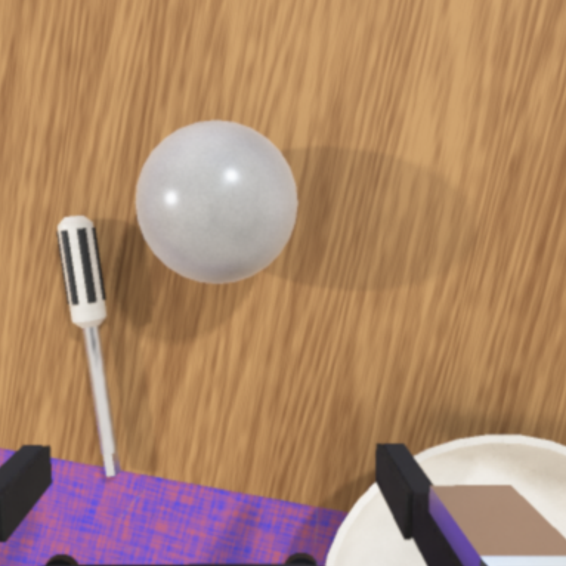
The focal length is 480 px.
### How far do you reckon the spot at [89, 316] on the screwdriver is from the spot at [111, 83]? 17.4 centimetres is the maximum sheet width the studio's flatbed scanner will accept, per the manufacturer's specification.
9.5 centimetres

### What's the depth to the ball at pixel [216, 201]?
14.2 centimetres

